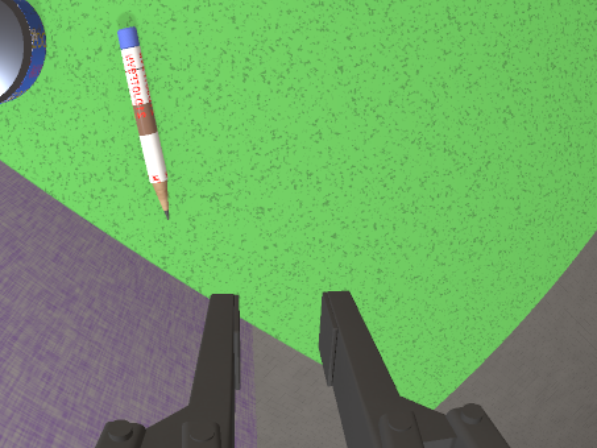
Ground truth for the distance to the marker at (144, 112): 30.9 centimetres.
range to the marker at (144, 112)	30.9 centimetres
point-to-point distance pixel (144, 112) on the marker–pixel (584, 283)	138.9 centimetres
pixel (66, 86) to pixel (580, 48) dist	41.3 centimetres
